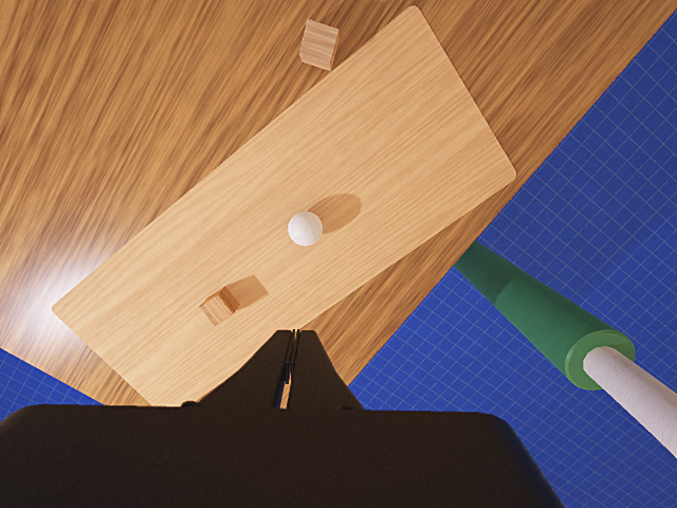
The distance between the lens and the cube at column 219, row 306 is 0.42 meters.
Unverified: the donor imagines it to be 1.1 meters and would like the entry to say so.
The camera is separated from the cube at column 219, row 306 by 0.42 meters.
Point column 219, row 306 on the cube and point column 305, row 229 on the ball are 0.14 meters apart.
